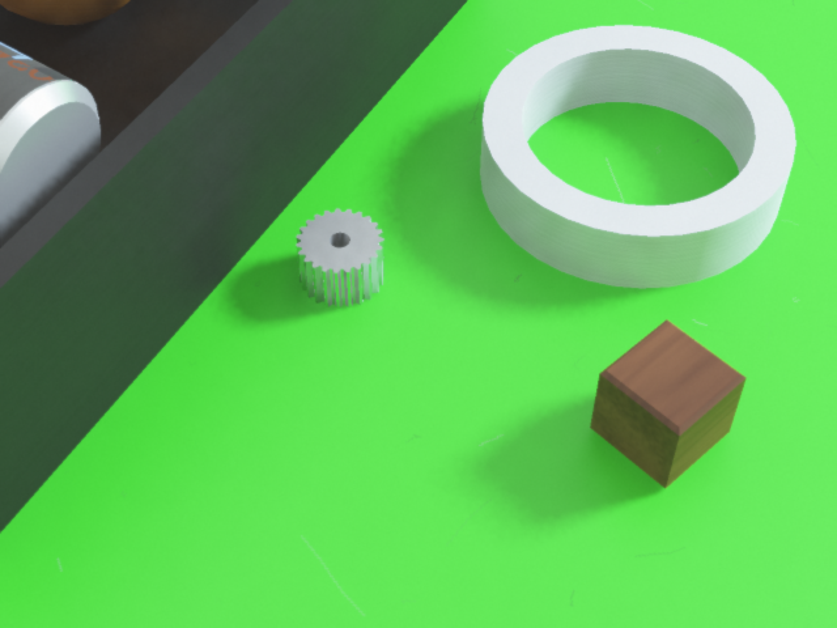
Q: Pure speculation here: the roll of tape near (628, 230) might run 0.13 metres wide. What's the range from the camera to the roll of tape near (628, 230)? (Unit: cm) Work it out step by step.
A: Real size ≈ 9.7 cm
Endpoints: (482, 131), (787, 182)
Apparent size = √((787 − 482)² + (182 − 131)²) = 309 px
Focal length ≈ 1330 px
Distance = focal length × real size / apparent size = 1330 × 9.7 / 309 = 41.8 cm
